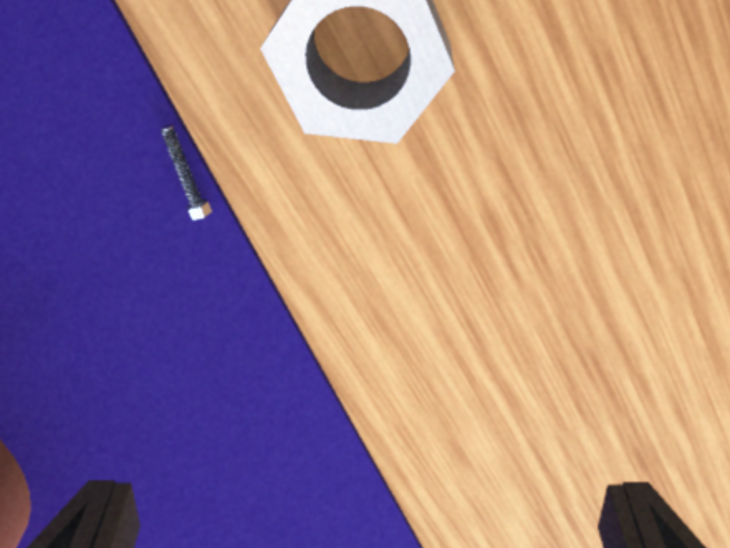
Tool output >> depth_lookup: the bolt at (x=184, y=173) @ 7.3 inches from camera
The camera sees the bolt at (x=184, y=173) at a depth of 7.3 inches.
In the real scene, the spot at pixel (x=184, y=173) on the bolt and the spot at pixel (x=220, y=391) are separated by 2.6 inches, point to point.
